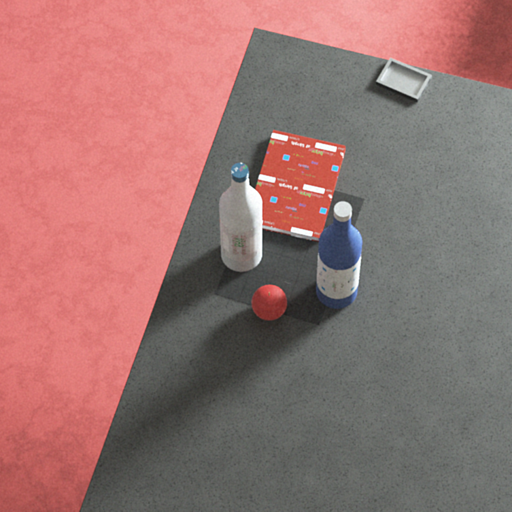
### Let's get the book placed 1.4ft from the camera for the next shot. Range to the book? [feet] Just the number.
11.4

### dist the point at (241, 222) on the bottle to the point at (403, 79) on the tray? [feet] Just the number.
1.8

